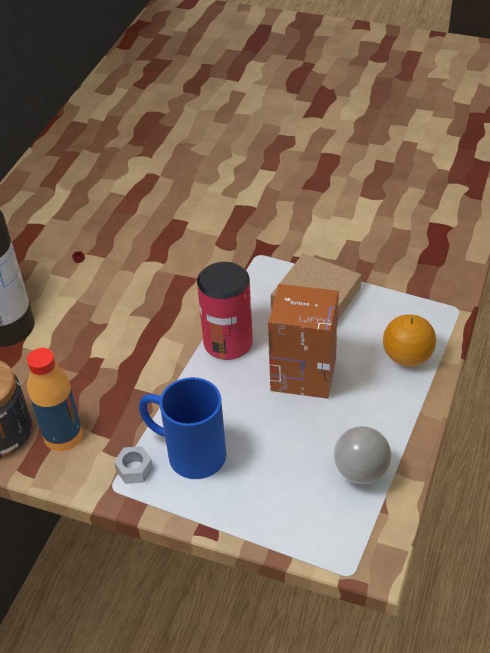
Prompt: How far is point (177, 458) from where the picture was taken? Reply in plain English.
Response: Around 112.4 cm.

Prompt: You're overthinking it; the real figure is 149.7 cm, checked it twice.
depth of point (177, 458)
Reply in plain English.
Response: It's 149.7 cm away.

